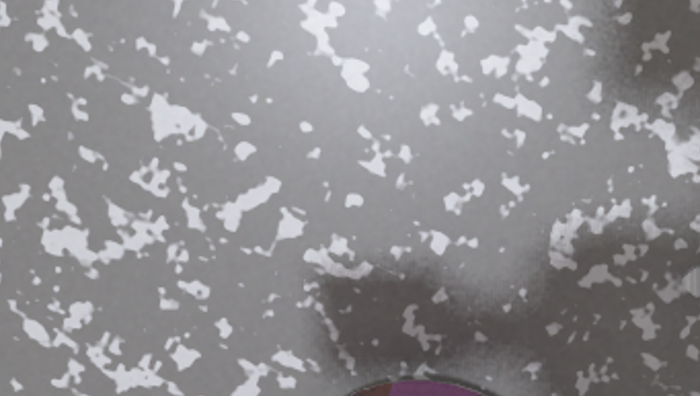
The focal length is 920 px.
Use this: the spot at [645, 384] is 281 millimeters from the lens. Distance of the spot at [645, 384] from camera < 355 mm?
yes
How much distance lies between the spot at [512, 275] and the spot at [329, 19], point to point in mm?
approx. 92 mm
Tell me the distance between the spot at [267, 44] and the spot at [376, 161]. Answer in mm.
approx. 45 mm
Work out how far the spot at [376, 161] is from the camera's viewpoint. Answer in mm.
approx. 282 mm
